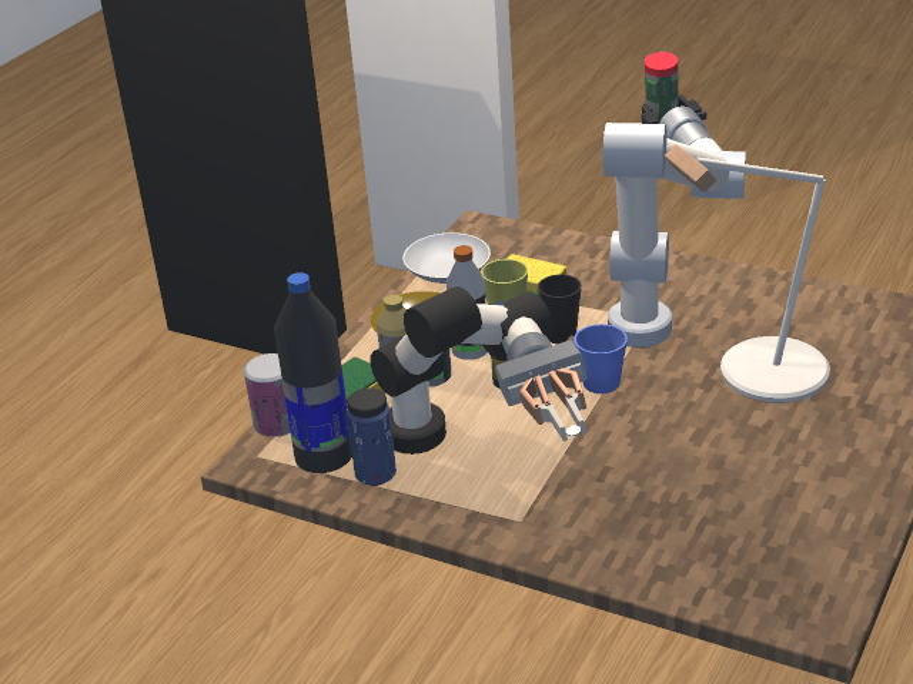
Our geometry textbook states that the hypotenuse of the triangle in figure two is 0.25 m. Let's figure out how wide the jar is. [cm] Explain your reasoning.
Depth ≈ 219.4 cm
Endpoints: (350, 439), (391, 434)
Apparent size = √((391 - 350)² + (439 - 434)²) = 41 px
Focal length ≈ 1540 px
True size = depth · apparent size / focal length = 219.4 · 41 / 1540 = 5.8 cm
